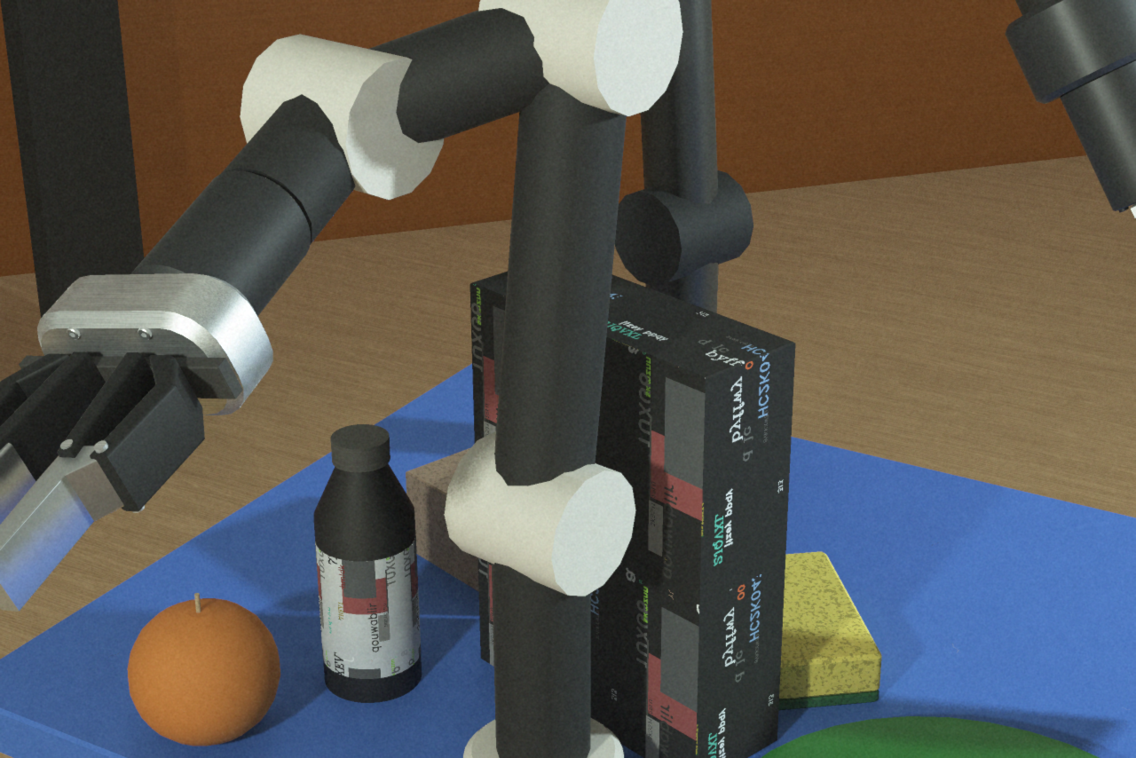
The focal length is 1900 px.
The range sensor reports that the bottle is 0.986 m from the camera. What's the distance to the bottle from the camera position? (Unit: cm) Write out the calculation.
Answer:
Depth ~ 98.6 cm (as stated)
No estimate is needed, so the answer is 98.6 cm.
